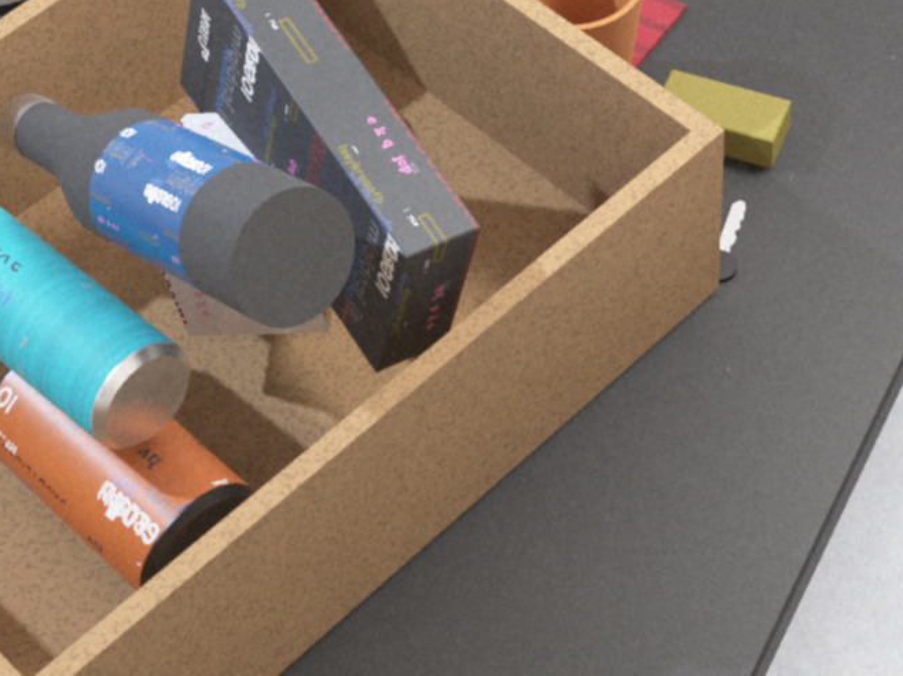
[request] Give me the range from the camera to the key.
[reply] About 1.194m
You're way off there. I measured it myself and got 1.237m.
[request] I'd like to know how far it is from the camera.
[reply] 1.237m
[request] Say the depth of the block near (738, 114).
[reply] About 1.266m
